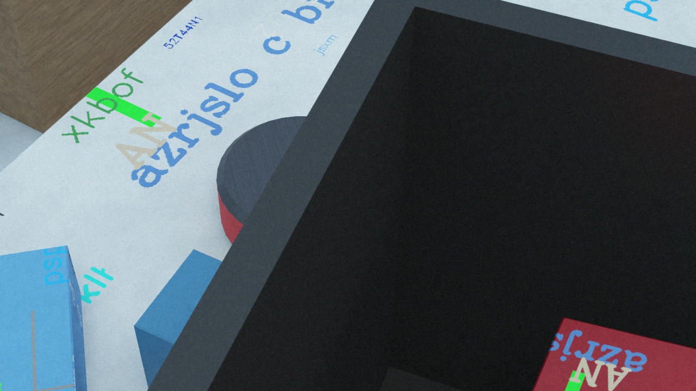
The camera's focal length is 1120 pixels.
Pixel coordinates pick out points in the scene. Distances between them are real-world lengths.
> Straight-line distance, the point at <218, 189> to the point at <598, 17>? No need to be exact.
about 29 cm
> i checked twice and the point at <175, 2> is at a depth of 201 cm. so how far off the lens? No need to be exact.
201 cm
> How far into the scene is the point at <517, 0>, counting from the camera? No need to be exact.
about 72 cm
